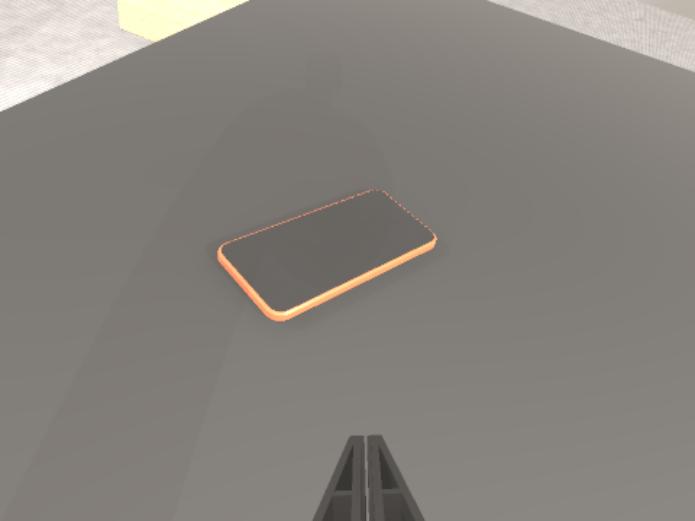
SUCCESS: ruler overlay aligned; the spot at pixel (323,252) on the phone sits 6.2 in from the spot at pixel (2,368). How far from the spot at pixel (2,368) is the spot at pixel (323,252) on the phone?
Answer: 6.2 in
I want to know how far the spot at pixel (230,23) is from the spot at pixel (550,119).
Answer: 12.3 in
